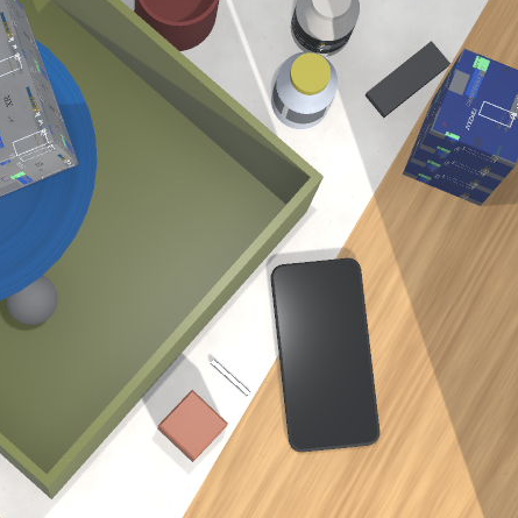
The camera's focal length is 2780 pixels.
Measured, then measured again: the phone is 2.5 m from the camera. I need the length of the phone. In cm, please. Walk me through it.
Depth = 250.0 cm (your figure)
Opposite edges: (314, 260), (335, 448)
Apparent span = √((335 − 314)² + (448 − 260)²) = 189 px
Real span = depth × apparent span ÷ focal length = 250.0 × 189 ÷ 2780 = 17.0 cm
